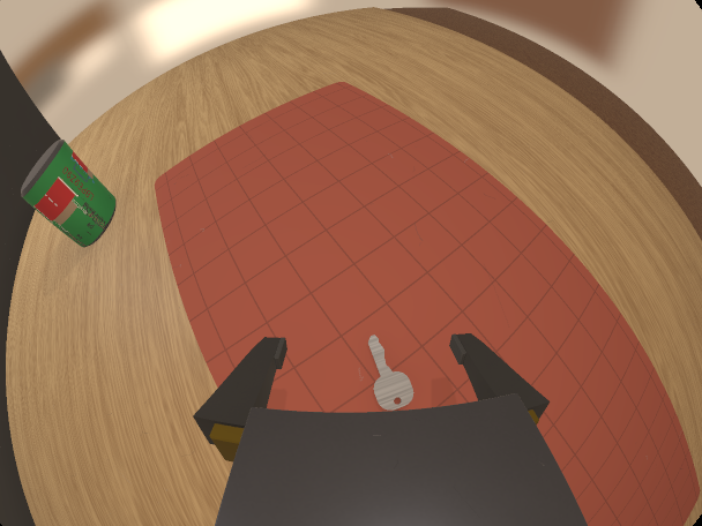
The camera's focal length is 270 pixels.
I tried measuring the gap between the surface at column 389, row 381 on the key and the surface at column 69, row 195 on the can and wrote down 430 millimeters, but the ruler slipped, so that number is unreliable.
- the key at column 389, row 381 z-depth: 134 millimeters
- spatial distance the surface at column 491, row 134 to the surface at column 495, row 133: 7 millimeters
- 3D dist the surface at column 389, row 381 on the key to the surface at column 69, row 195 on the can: 322 millimeters
